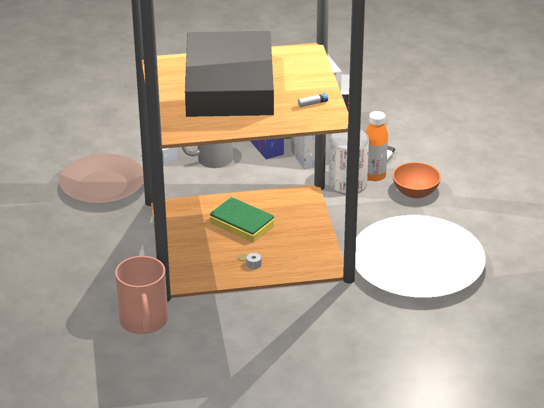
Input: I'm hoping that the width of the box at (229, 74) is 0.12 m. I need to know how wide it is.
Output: Approx. 0.15 m.
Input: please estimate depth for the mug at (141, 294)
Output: Approx. 2.39 m.
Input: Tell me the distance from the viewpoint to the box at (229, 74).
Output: Approx. 2.42 m.
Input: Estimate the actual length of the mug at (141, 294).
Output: Approx. 0.14 m.
